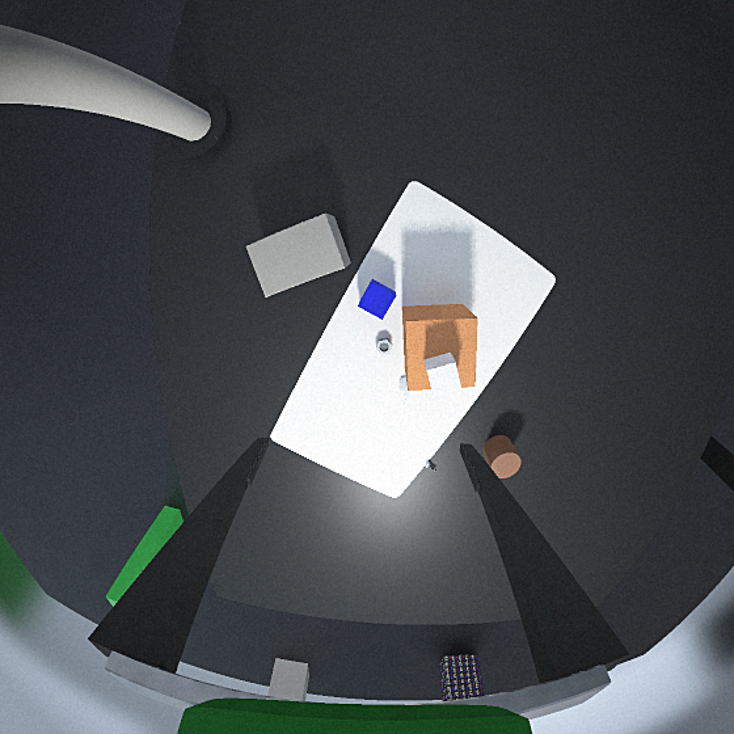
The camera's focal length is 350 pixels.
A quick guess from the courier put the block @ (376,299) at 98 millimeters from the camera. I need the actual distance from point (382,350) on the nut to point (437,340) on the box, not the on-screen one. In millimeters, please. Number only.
102

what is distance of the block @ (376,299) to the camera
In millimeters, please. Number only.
413

